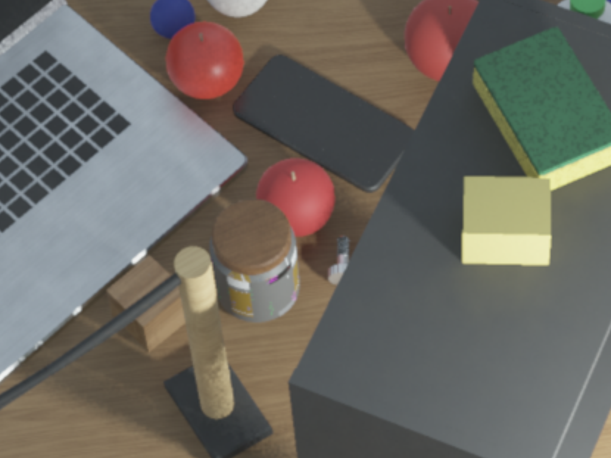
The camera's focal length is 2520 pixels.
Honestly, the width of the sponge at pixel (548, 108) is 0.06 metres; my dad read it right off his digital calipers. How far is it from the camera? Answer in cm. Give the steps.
Physical span ≈ 6.0 cm (given)
Edge pixels: (503, 135), (592, 83)
Span in the image = sqrt((592 - 503)^2 + (135 - 83)^2) = 103 px
Distance = focal length * physical span / span in the image = 2520 * 6.0 / 103 = 146.8 cm
